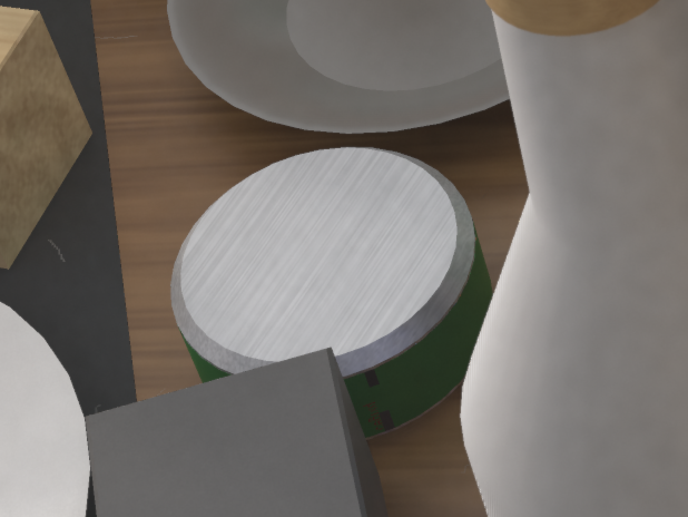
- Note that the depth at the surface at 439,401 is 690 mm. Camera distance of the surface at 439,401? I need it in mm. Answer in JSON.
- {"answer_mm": 690}
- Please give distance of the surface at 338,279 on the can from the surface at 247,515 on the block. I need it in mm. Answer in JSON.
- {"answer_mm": 95}
